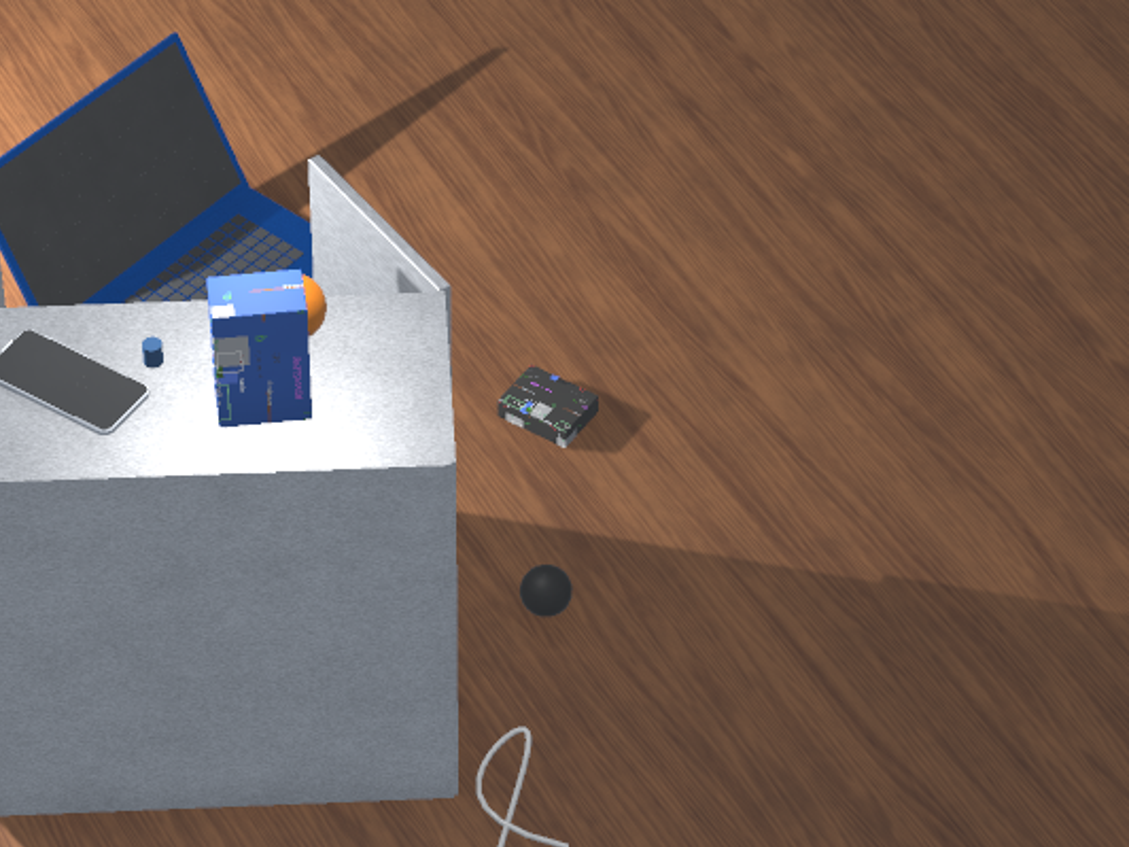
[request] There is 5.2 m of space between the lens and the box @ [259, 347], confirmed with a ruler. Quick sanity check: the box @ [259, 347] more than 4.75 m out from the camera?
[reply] Yes.
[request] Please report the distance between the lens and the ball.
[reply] ~5.97 m.
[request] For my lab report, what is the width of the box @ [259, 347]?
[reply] ~0.13 m.
